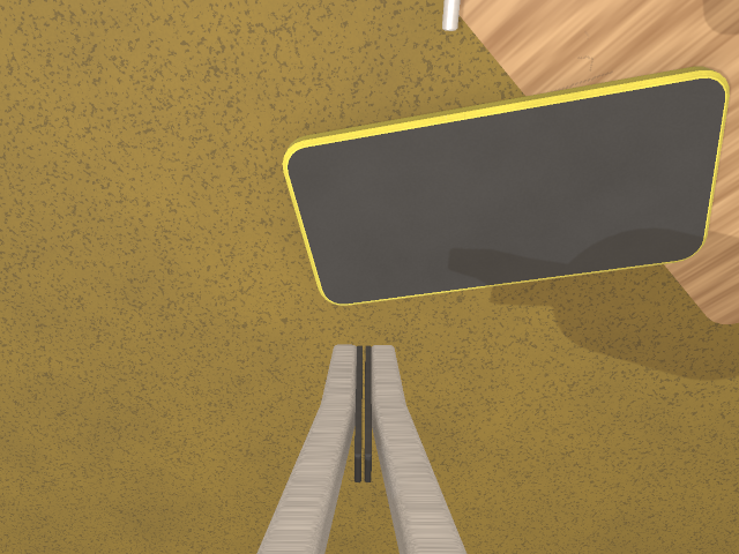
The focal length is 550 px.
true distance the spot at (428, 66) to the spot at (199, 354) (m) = 0.161
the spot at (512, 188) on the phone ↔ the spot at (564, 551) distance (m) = 0.245
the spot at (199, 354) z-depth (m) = 0.253
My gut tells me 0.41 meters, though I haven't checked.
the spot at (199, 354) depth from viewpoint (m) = 0.253
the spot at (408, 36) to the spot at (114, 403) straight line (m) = 0.22
